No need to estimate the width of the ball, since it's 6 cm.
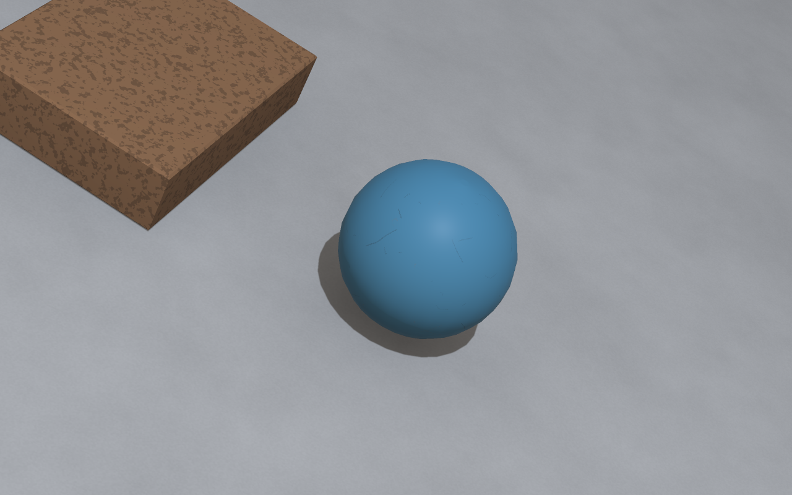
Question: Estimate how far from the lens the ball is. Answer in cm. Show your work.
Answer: Real size = 6.0 cm (from the question)
Opposite edges: (348, 288), (508, 208)
Size in the image = √((508 − 348)² + (288 − 208)²) = 179 px
Focal length ≈ 1650 px
Depth = focal length × real size ÷ size in the image = 1650 × 6.0 ÷ 179 = 55.3 cm
